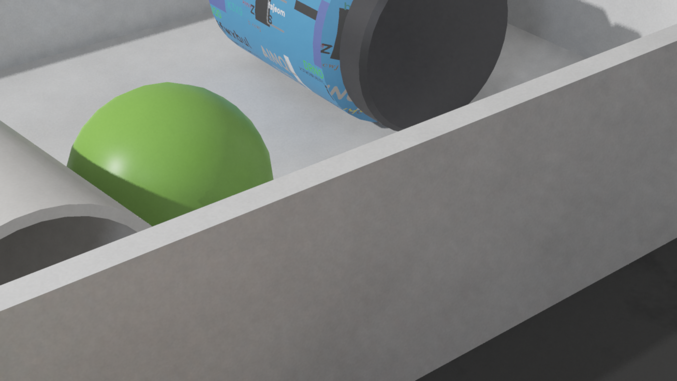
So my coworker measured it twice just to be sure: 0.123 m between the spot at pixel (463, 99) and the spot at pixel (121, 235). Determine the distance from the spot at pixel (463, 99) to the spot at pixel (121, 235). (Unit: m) 0.123 m
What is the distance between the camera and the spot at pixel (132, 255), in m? 0.151 m
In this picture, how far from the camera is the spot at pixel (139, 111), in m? 0.207 m
